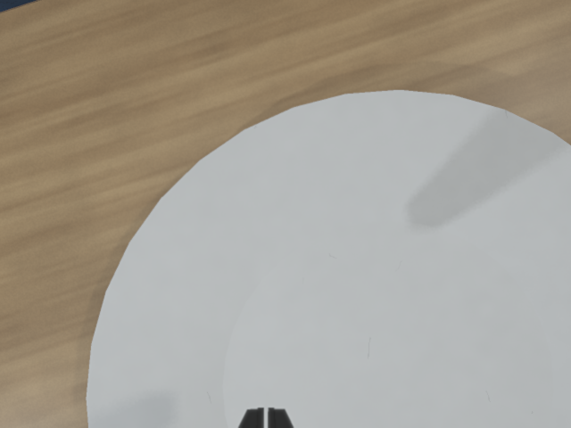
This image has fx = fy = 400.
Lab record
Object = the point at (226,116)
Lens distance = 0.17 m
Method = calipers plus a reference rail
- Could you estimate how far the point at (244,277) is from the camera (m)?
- ~0.16 m.
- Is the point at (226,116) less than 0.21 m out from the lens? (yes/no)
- Yes.
